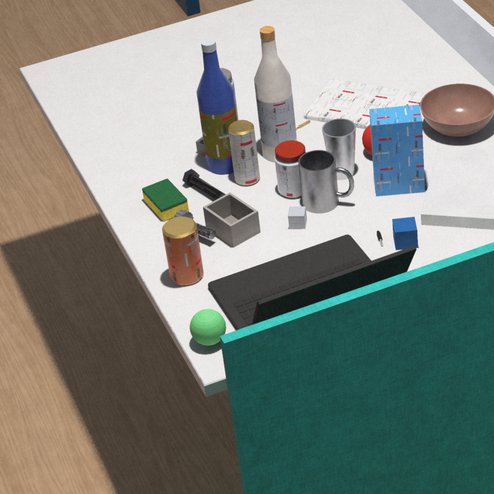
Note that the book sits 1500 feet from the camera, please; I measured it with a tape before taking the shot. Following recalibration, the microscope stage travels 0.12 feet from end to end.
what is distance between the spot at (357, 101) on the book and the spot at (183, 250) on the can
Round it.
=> 2 feet.
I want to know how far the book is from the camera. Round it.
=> That 1500 feet doesn't fit this picture. I'd estimate 11 feet.
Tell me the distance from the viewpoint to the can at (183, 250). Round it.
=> 10 feet.
